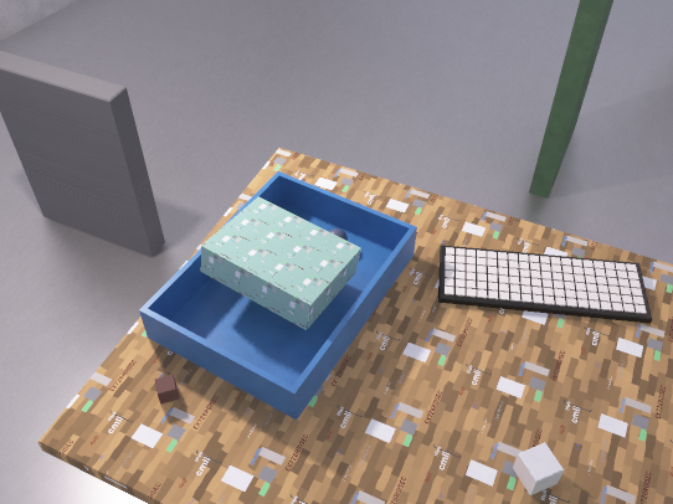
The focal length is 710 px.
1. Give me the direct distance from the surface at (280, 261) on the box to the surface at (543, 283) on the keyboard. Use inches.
18.4
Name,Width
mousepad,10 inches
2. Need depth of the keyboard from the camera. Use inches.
49.1
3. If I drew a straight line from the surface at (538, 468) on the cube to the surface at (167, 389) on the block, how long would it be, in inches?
21.9
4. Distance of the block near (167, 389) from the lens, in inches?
43
